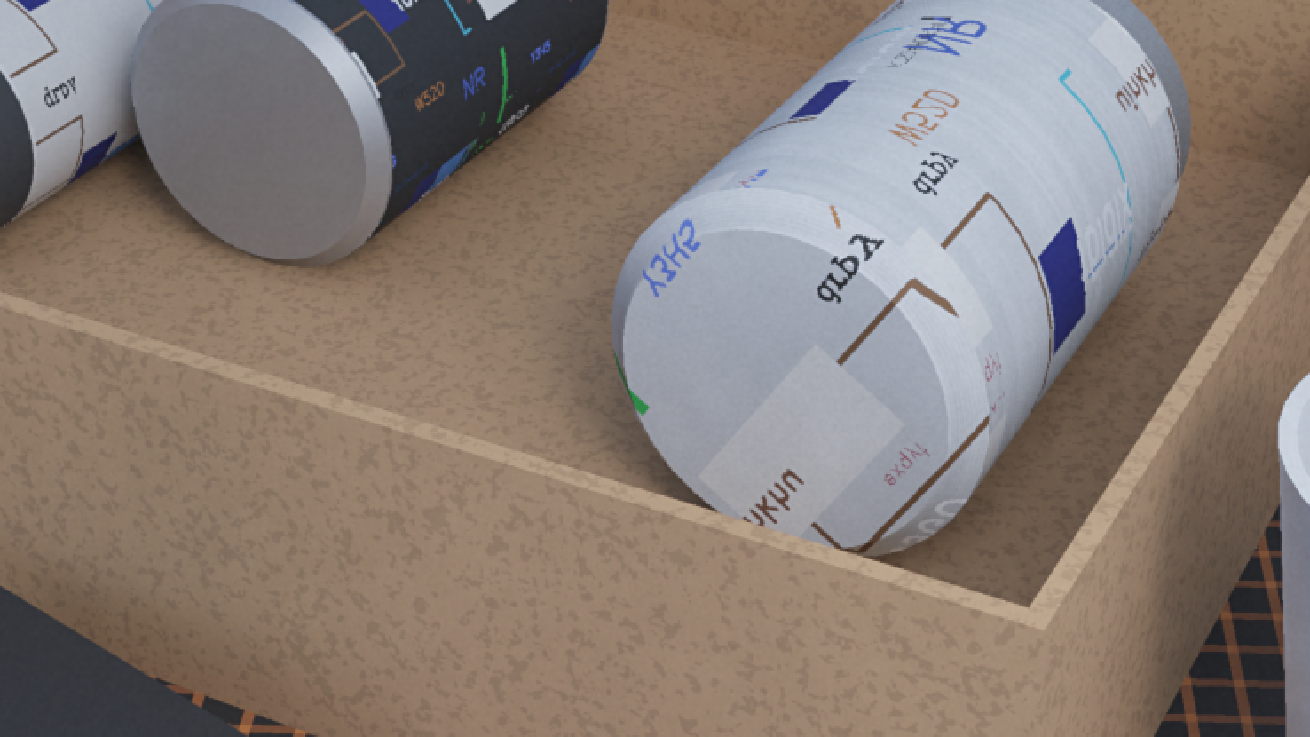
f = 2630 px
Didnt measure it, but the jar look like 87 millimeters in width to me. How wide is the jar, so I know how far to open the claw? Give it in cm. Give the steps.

Distance ≈ 53.8 cm
Edges: (776, 110), (1049, 384)
Size in the image = √((1049 − 776)² + (384 − 110)²) = 387 px
True size = distance × size in the image / focal length = 53.8 × 387 / 2630 = 7.9 cm
